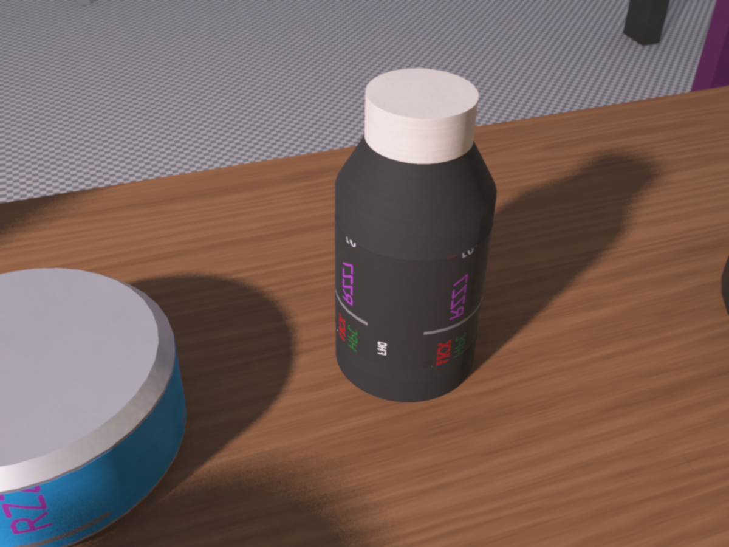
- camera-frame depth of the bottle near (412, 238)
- Its depth is about 0.217 m.
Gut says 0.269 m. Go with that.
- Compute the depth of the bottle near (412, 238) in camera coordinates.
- Roughly 0.217 m.
